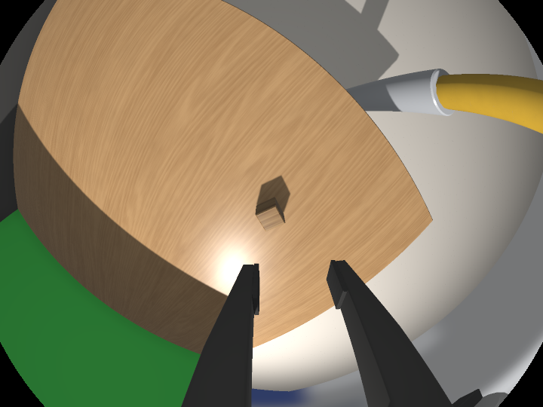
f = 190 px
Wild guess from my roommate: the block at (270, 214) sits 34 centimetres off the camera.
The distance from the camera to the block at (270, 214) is 26.8 centimetres.
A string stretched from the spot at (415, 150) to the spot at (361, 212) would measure 91.4 centimetres.
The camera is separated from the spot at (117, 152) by 24.6 centimetres.
